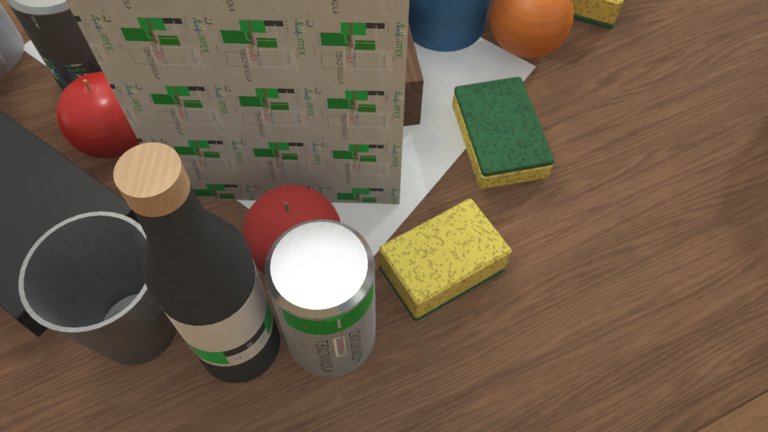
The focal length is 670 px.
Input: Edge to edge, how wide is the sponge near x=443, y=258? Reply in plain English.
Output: For the sponge near x=443, y=258, the width is 61mm.
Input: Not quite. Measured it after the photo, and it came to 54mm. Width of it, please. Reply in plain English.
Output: The true width of the sponge near x=443, y=258 is 54mm.
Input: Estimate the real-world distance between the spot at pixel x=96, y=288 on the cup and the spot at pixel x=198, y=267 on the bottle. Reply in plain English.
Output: The distance from the spot at pixel x=96, y=288 on the cup to the spot at pixel x=198, y=267 on the bottle is 159mm.
